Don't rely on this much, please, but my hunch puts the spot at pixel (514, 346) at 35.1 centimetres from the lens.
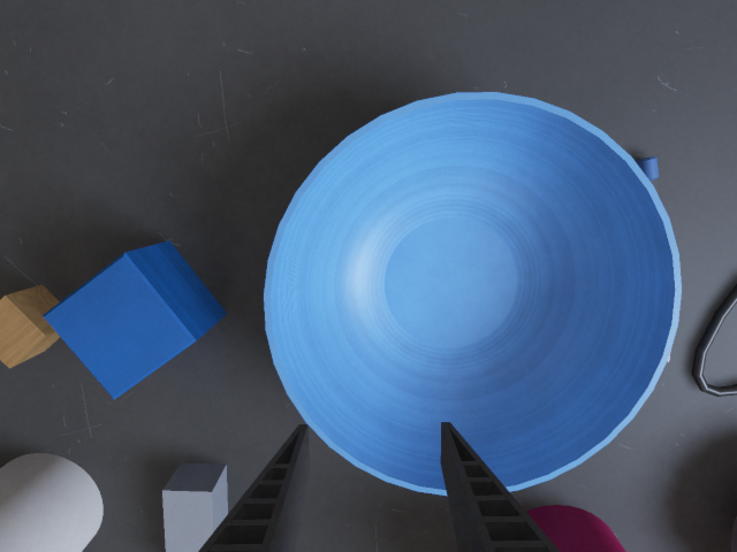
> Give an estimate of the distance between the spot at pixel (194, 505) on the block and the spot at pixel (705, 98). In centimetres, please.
~37.2 centimetres
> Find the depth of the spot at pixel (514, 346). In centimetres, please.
~28.7 centimetres
